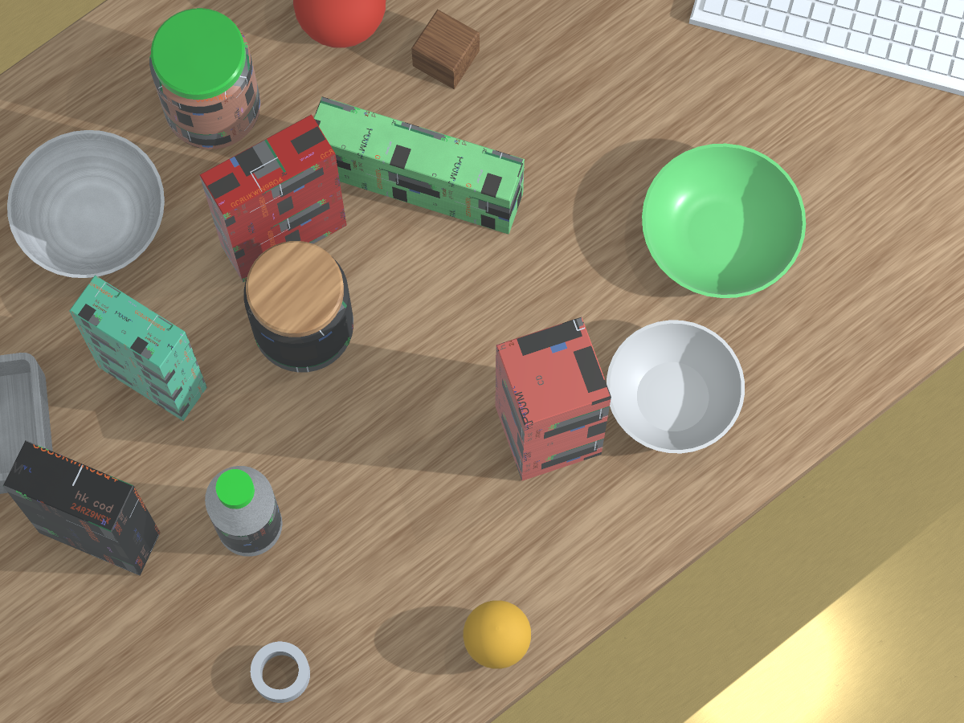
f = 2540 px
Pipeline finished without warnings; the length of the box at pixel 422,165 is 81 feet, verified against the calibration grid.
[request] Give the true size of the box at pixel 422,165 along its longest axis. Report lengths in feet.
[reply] It looks closer to 0.6 feet, so I'd double-check that 81 feet.
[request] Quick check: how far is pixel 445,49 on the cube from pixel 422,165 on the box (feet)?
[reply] about 0.4 feet
